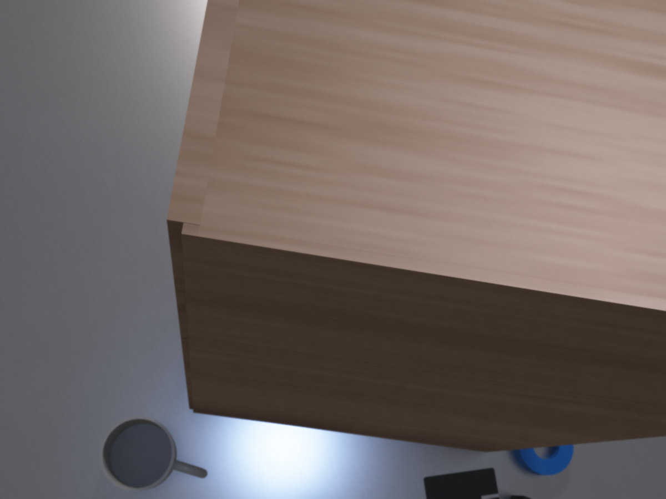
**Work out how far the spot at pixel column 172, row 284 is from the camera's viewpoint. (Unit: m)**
Estimated at 0.98m.

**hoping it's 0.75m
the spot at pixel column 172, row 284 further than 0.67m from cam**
Yes.

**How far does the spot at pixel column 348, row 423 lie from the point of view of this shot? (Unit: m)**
The depth is 0.83m.

